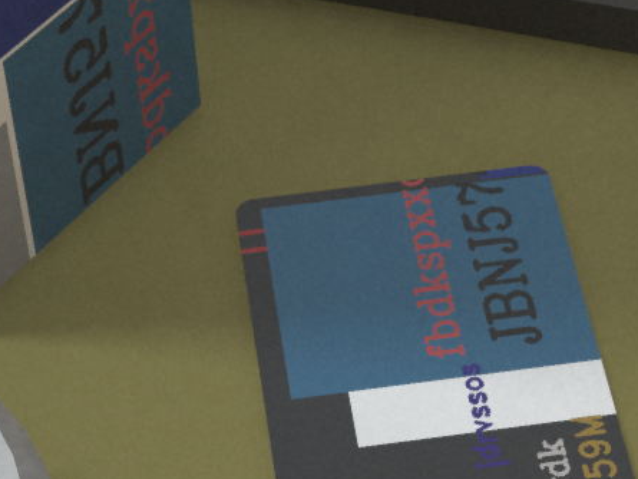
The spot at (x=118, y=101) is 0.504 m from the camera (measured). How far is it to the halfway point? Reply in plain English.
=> It works out to 0.252 m.
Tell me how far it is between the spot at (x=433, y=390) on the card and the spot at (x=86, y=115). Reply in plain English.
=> I get 0.088 m.
